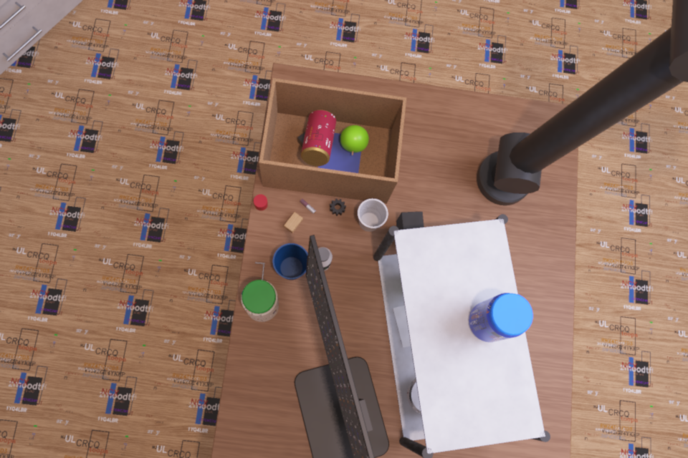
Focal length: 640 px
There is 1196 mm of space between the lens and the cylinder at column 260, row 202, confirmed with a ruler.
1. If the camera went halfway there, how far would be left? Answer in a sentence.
That comes to 598 mm.
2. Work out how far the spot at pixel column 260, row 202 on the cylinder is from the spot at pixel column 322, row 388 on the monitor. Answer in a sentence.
It comes to 362 mm.
